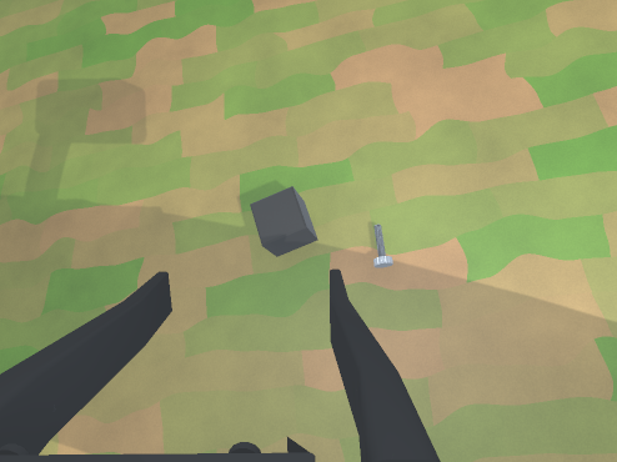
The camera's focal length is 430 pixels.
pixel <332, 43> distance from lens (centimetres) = 27.6
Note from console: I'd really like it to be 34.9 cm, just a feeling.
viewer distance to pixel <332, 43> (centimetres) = 27.6
